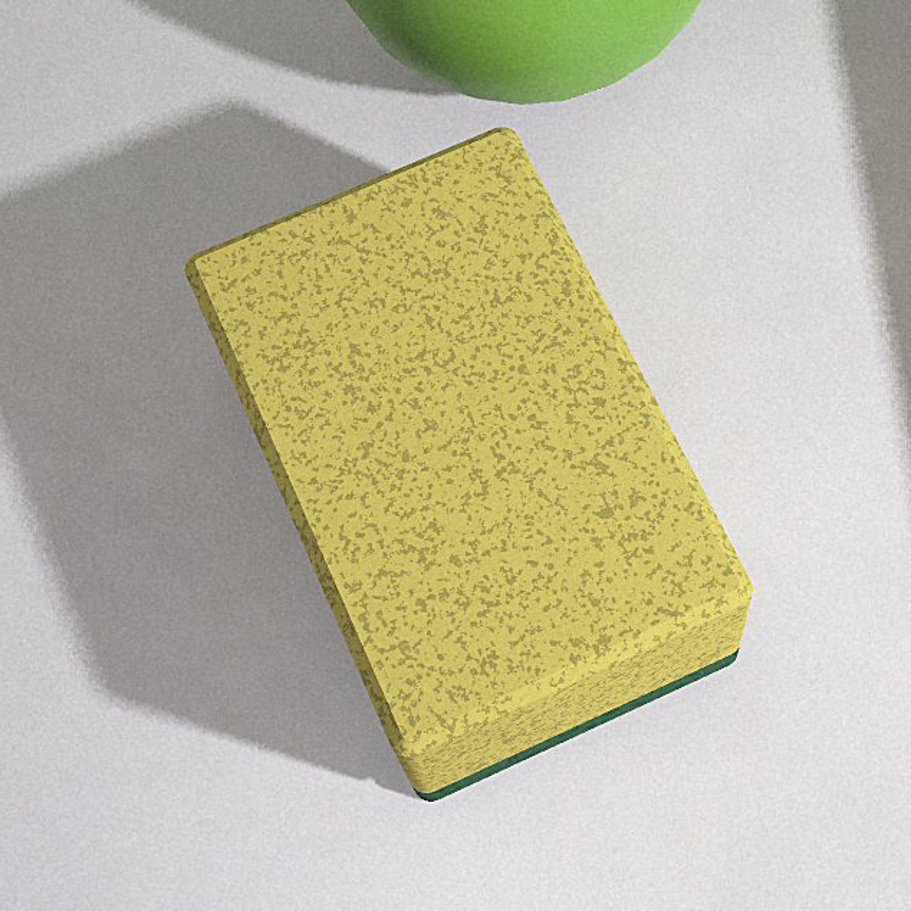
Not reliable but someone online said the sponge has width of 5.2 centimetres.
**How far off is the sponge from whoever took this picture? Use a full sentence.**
Along the camera's viewing axis, the sponge is 27.2 centimetres out.

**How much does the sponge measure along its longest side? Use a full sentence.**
Along its longest axis, the sponge measures 9 centimetres.

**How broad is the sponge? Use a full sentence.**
In reality, the sponge is 5.5 centimetres wide.

